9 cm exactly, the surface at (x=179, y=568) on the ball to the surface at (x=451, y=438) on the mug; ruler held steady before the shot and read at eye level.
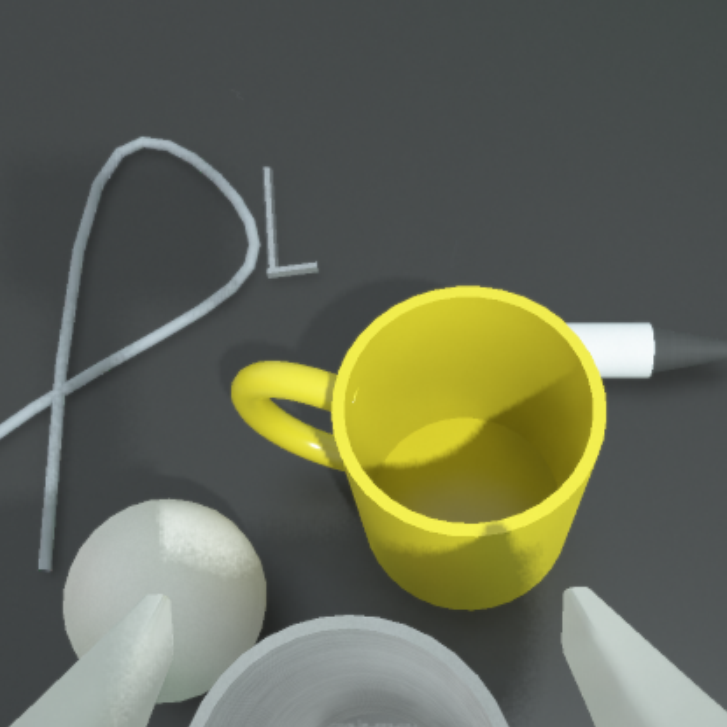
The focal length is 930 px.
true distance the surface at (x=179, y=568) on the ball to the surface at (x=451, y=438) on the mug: 9 cm.
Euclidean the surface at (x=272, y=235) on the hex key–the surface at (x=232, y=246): 1.4 cm.
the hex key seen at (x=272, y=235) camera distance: 30.1 cm.
